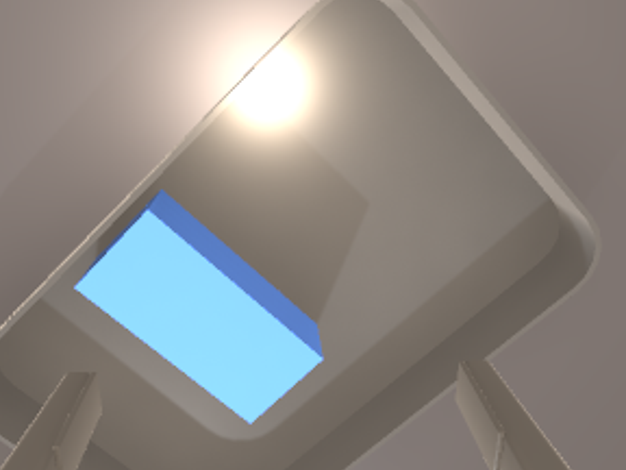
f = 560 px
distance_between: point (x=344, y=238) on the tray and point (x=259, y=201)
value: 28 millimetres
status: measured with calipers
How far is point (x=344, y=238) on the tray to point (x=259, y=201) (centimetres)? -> 2.8 cm
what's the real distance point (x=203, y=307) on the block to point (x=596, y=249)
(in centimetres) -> 10.8 cm
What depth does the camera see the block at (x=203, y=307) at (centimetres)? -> 15.3 cm
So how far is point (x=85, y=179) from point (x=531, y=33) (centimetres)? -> 13.2 cm
